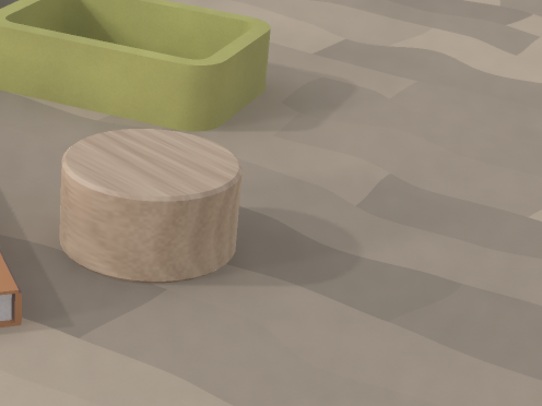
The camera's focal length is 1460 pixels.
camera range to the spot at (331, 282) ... 46 centimeters
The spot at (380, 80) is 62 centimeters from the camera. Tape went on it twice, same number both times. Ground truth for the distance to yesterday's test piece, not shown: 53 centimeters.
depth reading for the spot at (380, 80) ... 62 centimeters
